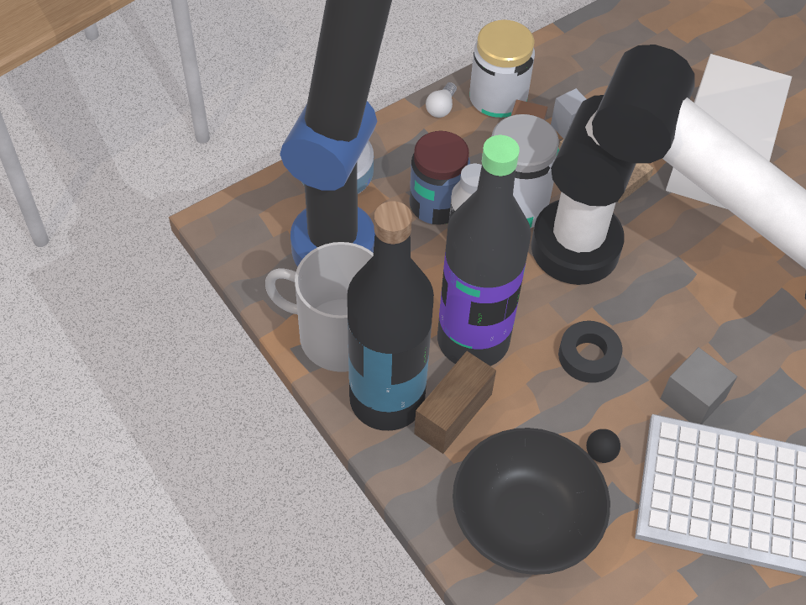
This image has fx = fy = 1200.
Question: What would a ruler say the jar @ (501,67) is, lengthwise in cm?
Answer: approx. 11.1 centimetres

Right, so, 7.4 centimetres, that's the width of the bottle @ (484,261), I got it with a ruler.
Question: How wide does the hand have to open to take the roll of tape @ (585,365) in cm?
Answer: approx. 6.2 centimetres

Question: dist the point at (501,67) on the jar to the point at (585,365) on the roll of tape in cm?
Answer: approx. 36.2 centimetres

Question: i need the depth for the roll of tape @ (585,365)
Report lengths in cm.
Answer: approx. 121.1 centimetres

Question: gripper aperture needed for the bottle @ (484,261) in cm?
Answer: 7.4 centimetres

